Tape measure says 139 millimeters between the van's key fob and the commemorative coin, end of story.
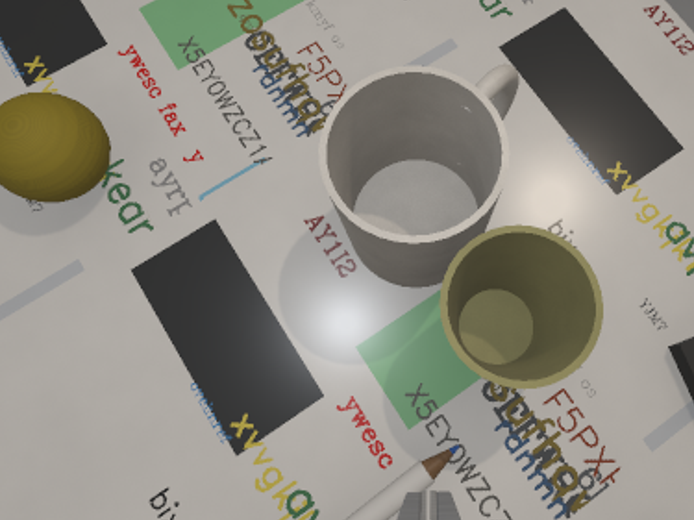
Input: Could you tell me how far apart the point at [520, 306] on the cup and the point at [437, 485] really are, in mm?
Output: 100 millimeters
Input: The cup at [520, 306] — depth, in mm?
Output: 311 millimeters
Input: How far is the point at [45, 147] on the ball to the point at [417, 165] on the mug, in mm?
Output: 184 millimeters
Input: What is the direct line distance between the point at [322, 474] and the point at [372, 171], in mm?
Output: 159 millimeters
